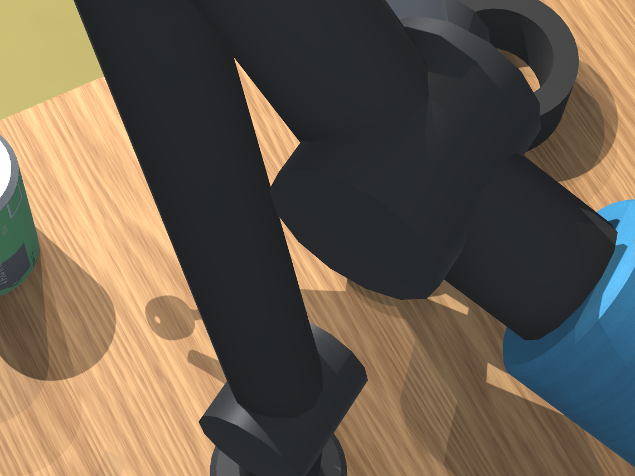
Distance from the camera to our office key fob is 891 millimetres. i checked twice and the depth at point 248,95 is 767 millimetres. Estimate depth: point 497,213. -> 342 millimetres
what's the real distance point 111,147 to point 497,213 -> 434 millimetres
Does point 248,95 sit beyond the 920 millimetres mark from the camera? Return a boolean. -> false
